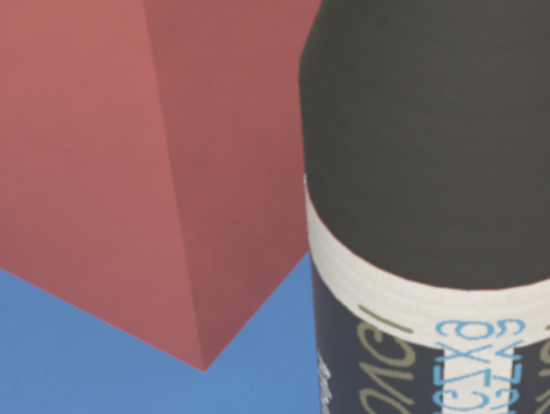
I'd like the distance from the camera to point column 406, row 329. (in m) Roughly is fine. 0.22 m
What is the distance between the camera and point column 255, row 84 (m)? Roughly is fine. 0.31 m
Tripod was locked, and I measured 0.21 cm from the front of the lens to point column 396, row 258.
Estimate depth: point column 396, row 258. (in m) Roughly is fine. It looks closer to 0.21 m, so I'd double-check that 0.21 cm.
